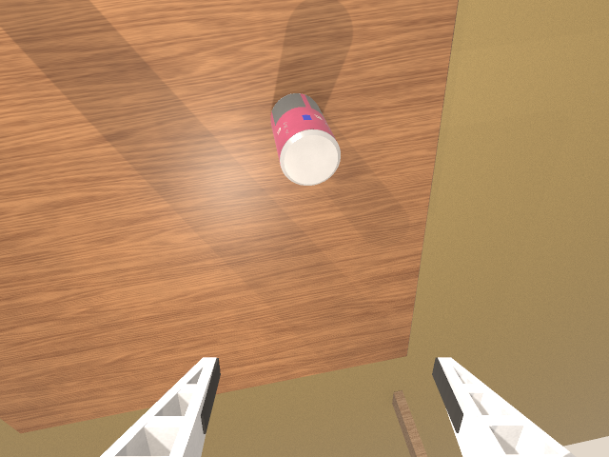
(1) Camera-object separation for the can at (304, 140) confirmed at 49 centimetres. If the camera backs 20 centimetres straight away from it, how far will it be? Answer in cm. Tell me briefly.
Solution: That would be 69 centimetres.
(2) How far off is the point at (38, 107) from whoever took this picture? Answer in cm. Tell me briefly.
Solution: The depth at the point at (38, 107) is 56 centimetres.
